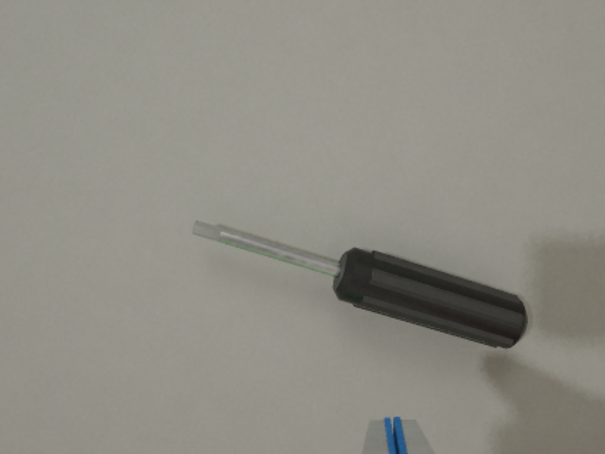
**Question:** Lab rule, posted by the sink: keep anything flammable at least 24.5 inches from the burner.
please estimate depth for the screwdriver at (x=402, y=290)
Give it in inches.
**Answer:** 7.6

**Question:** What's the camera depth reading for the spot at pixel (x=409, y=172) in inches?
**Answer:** 8.2

